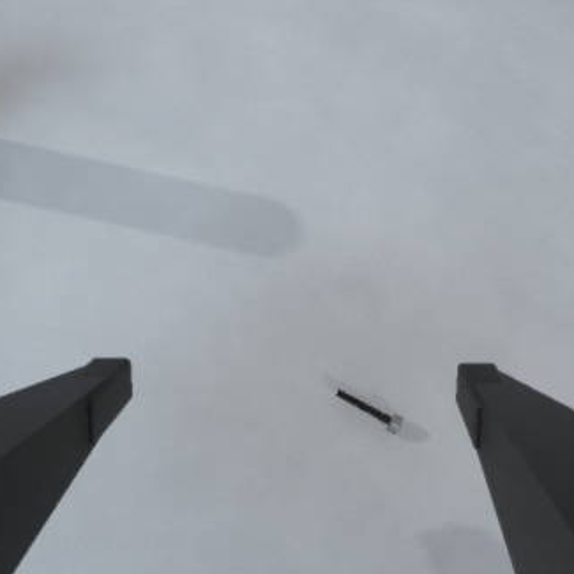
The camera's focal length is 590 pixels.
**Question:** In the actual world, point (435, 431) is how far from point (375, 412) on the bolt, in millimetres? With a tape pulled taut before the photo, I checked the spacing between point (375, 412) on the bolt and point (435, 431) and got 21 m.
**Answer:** I think there's been a mix-up: it looks like 21 millimetres, not 21 m.

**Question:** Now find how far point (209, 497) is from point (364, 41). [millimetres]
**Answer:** 241 millimetres

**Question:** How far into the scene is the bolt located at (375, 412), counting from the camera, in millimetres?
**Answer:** 180 millimetres

